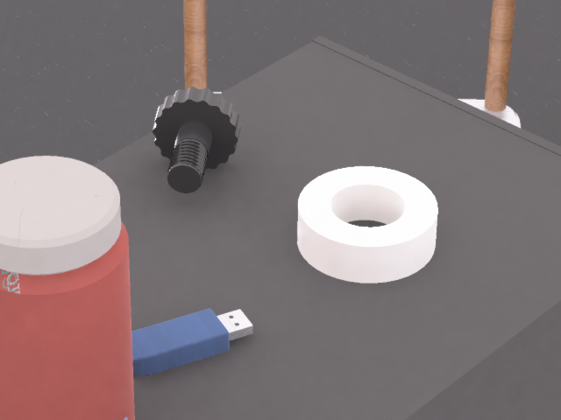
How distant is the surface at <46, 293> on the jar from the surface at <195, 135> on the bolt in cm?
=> Approx. 21.6 centimeters
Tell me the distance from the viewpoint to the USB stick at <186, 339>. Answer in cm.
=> Approx. 81.4 centimeters
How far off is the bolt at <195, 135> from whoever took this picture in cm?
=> Approx. 90.5 centimeters
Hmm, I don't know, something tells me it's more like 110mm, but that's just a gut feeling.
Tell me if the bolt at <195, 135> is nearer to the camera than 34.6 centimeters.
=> No
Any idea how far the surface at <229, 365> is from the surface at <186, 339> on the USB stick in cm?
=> Approx. 2 centimeters
